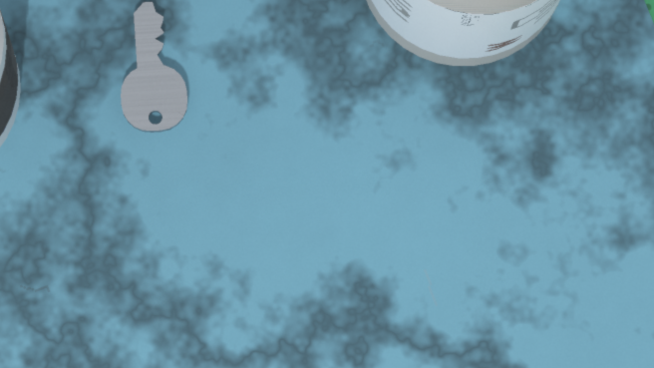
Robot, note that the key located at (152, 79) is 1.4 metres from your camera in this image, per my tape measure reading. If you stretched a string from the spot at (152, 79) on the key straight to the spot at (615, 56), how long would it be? 0.161 metres.
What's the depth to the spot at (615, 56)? 1.409 metres.
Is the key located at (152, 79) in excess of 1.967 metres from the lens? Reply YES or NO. NO.
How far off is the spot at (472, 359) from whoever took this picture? 1.395 metres.
